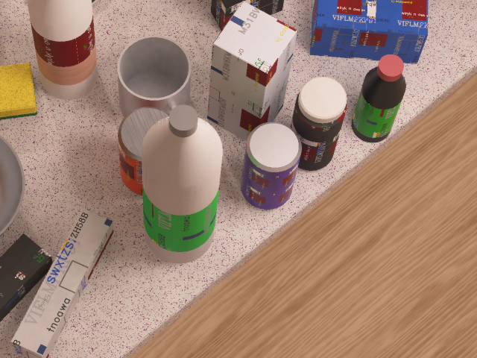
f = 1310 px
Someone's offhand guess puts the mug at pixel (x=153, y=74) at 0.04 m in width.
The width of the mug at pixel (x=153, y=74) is 0.09 m.
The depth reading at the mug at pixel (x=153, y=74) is 1.72 m.
